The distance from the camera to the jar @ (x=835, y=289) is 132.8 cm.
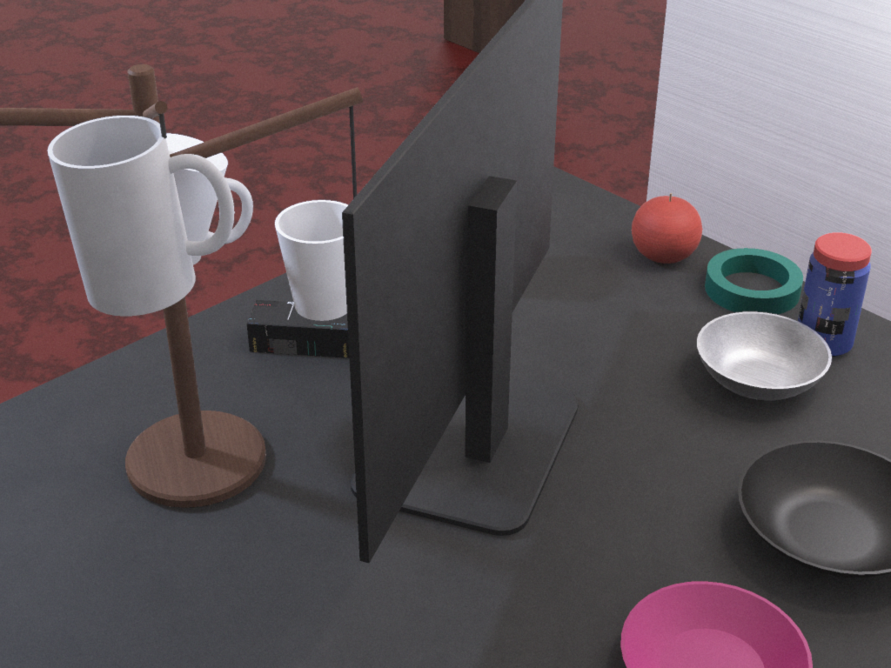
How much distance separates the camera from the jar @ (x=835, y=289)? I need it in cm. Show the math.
Distance ≈ 132.8 cm (as stated)
No estimate is needed, so the answer is 132.8 cm.
